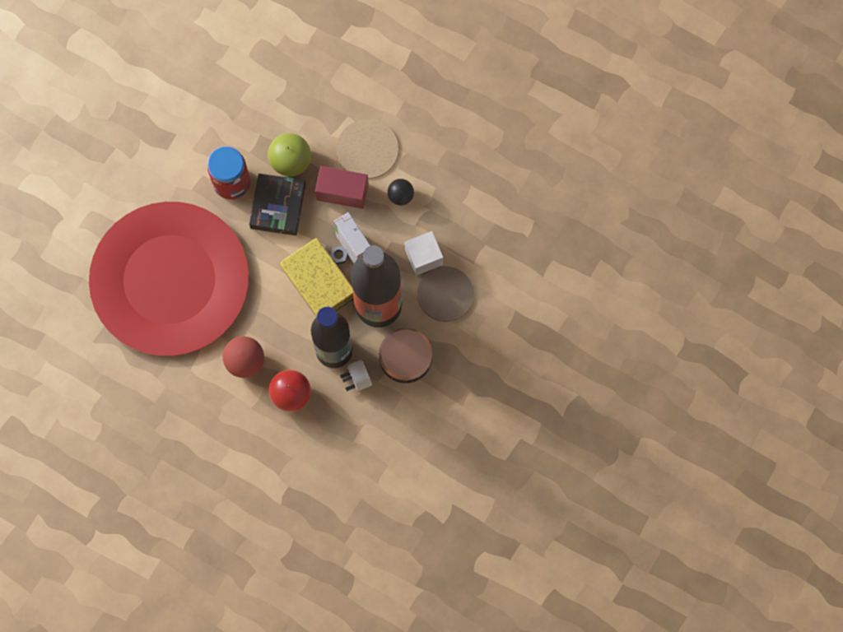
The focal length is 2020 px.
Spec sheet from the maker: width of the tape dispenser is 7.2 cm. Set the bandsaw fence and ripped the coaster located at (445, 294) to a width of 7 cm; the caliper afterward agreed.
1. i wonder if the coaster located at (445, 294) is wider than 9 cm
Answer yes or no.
no
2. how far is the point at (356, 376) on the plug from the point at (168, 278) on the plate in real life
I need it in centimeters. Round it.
27
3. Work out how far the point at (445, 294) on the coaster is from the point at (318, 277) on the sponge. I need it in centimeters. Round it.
16
